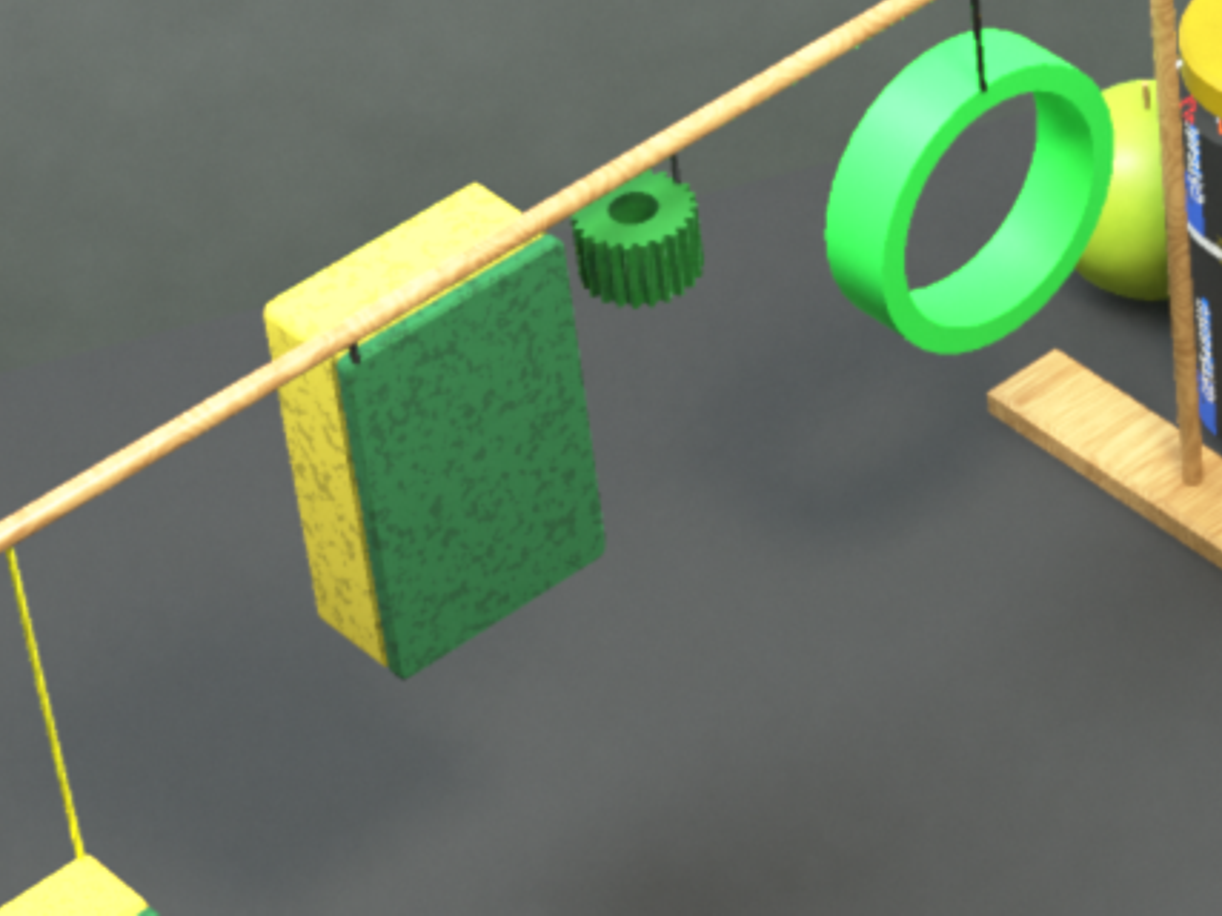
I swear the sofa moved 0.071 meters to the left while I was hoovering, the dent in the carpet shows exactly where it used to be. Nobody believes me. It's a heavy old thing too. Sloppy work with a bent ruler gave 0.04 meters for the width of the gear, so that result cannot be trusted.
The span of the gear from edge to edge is 0.03 meters.
